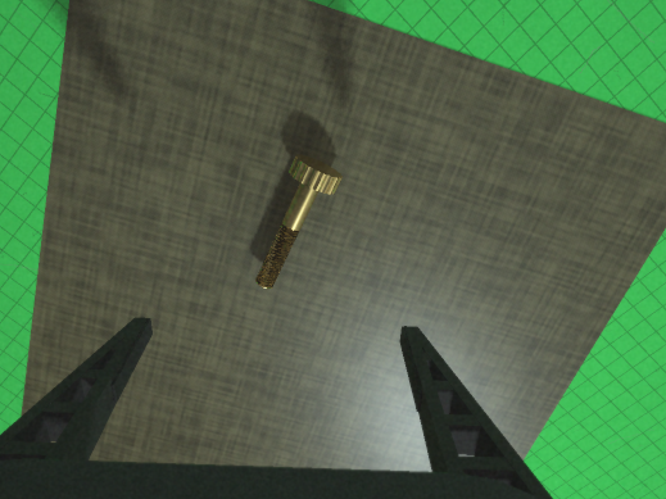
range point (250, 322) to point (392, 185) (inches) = 3.4
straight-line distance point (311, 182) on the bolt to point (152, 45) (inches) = 3
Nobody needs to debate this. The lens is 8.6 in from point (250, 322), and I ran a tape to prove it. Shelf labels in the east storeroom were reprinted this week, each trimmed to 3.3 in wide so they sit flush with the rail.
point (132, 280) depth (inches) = 8.2
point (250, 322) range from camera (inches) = 8.6
